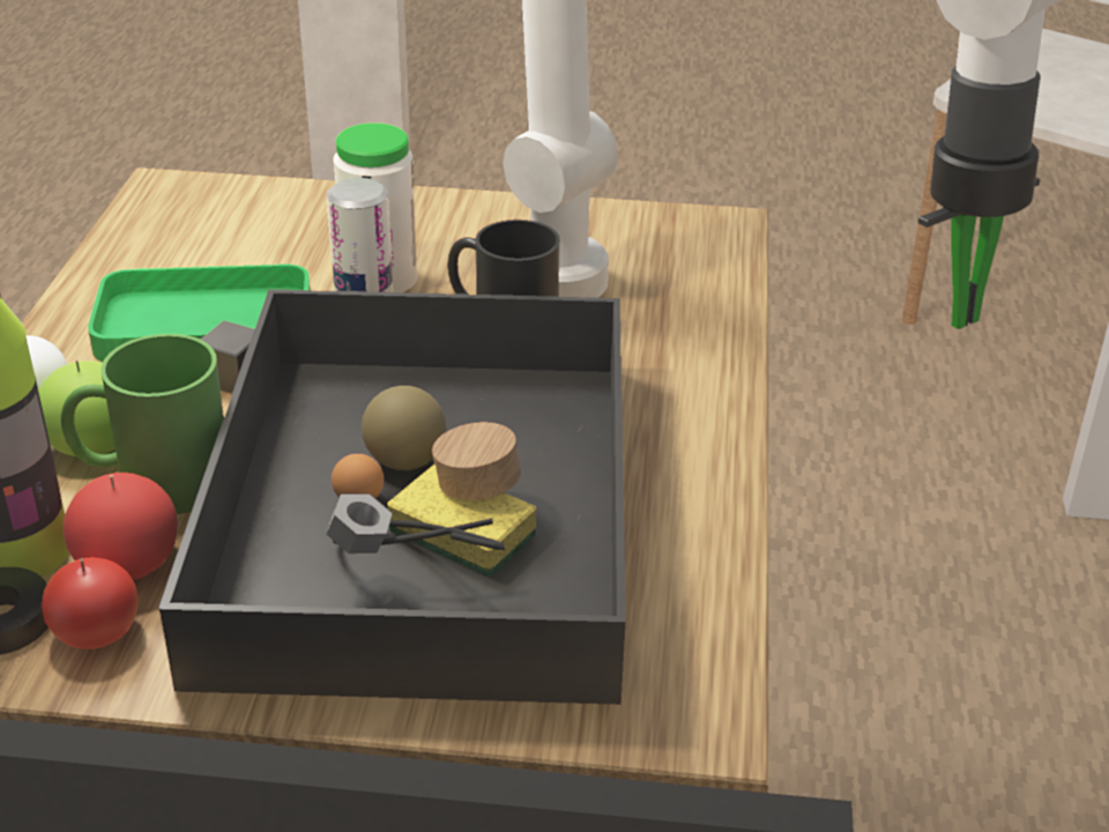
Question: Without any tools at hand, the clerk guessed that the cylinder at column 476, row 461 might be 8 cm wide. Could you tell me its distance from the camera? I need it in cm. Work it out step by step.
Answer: Actual size ≈ 6.1 cm
Endpoints: (435, 469), (516, 454)
Size in pixels = √((516 - 435)² + (469 - 454)²) = 82 px
Focal length ≈ 1550 px
Distance = focal length × actual size / size in pixels = 1550 × 6.1 / 82 = 115.3 cm
